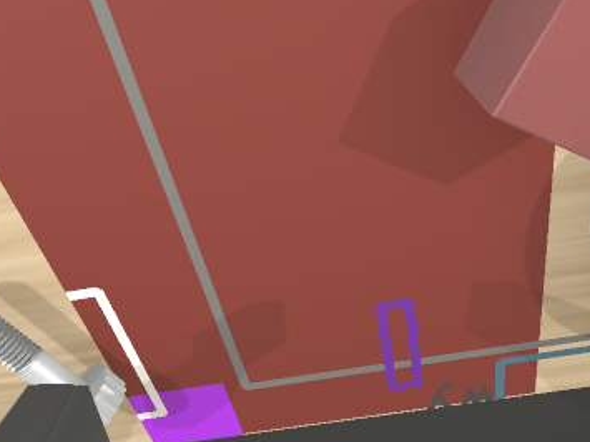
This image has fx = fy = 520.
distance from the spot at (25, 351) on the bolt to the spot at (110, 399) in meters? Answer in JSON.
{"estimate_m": 0.034}
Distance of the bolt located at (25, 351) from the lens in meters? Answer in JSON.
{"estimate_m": 0.183}
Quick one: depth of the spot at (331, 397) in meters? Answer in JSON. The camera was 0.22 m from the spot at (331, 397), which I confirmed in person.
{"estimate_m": 0.22}
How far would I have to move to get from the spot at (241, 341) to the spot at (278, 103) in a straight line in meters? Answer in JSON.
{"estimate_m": 0.096}
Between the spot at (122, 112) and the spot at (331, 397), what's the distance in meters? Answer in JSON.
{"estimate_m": 0.141}
